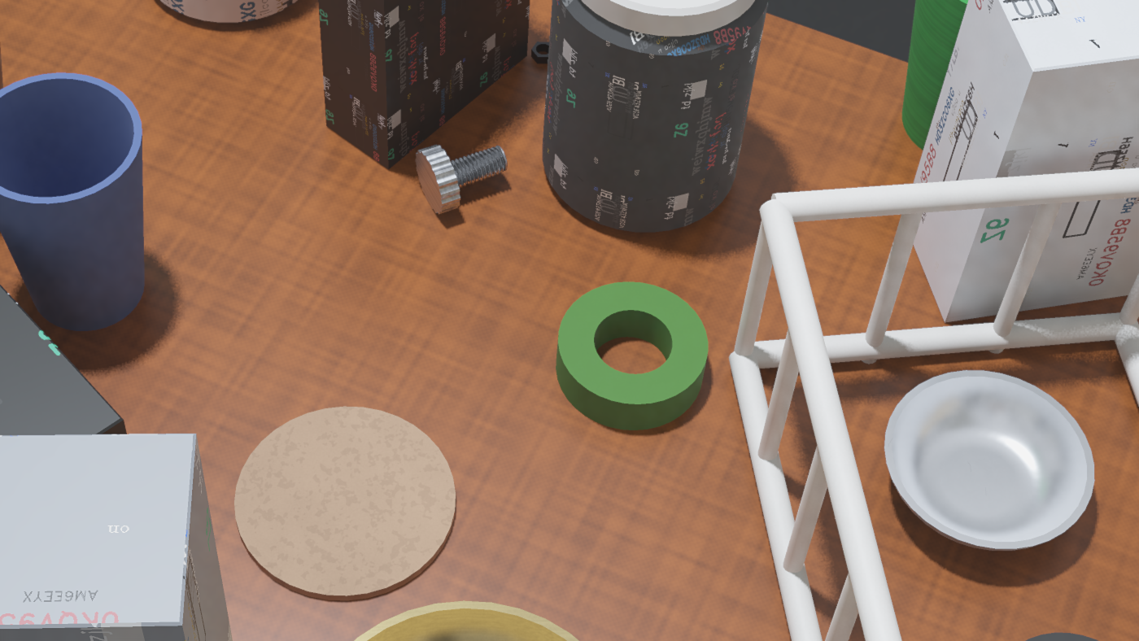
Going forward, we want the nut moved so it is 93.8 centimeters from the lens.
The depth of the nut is 92.4 centimeters.
